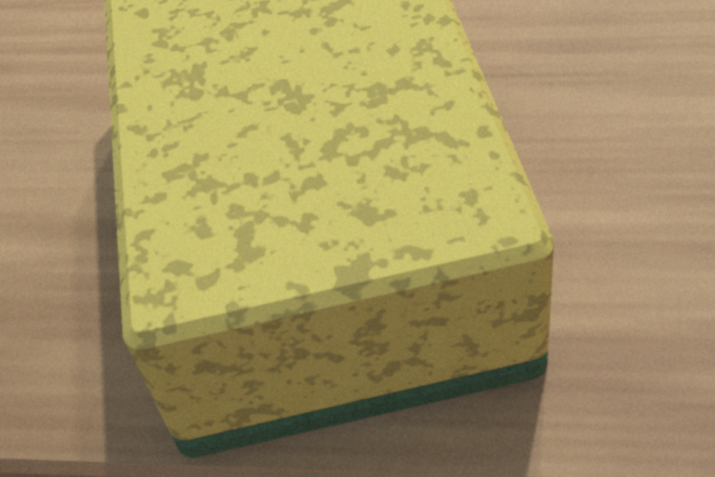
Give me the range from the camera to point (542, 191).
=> 23 centimeters
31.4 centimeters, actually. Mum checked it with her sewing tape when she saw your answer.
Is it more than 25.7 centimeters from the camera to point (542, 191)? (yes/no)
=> yes
